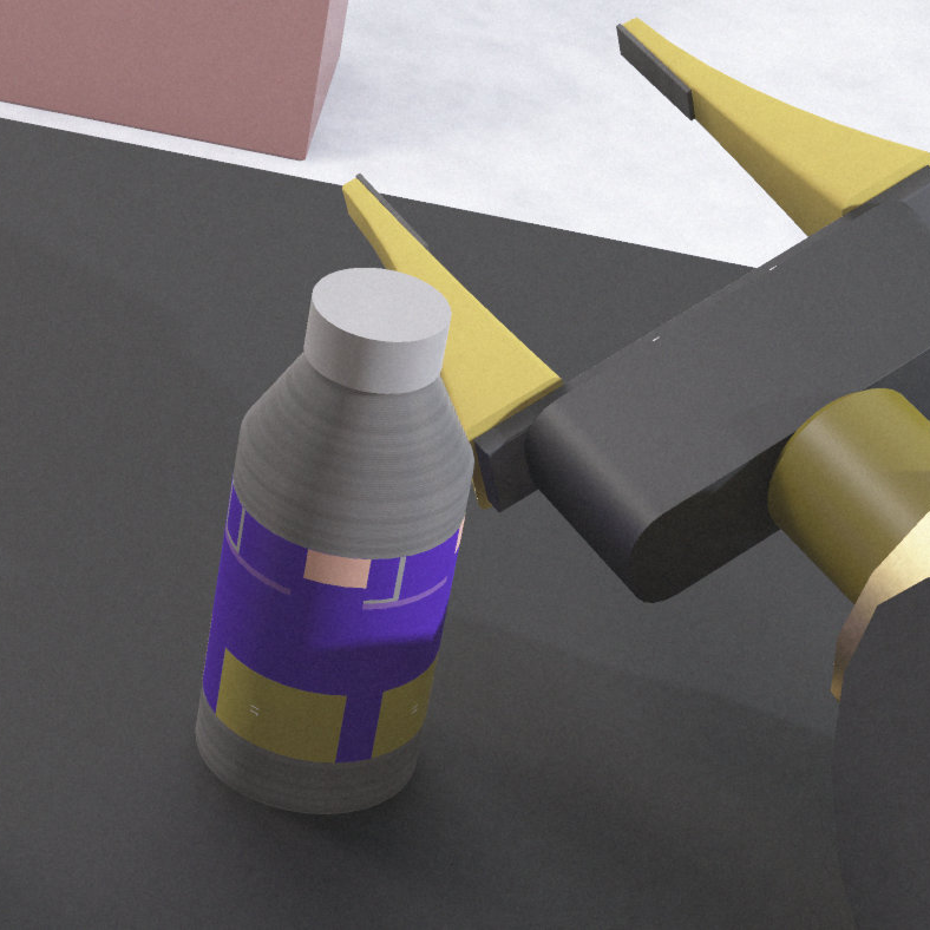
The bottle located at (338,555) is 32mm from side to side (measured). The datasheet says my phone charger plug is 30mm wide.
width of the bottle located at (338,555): 32mm
